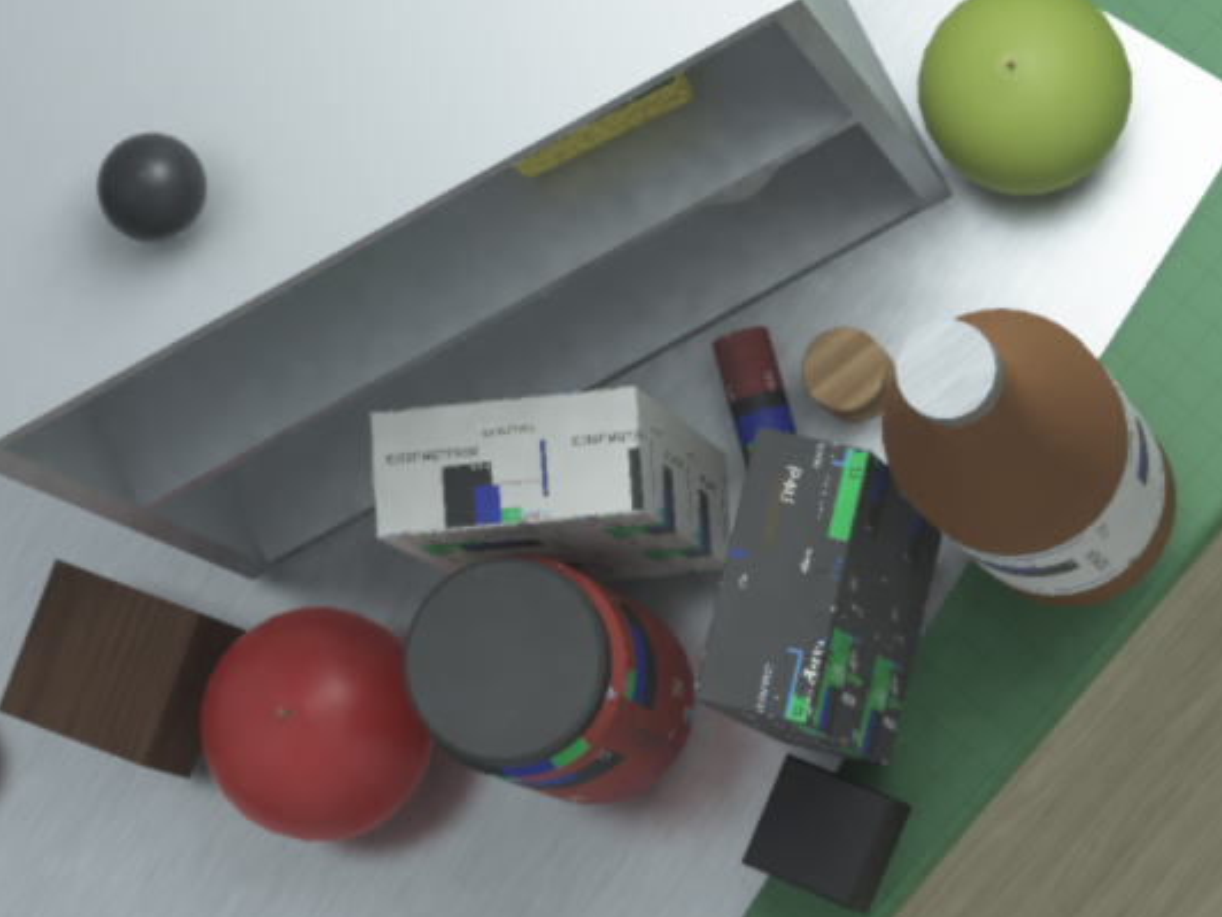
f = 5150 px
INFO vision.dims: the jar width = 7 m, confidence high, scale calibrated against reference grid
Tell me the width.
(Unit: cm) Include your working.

7 m can't be right, so I'll go by the picture.
Distance ≈ 171.7 cm
Endpoints: (500, 777), (597, 584)
Apparent size = sqrt((597 - 500)^2 + (777 - 584)^2) = 216 px
Actual size = distance * apparent size / focal length = 171.7 * 216 / 5150 = 7.2 cm
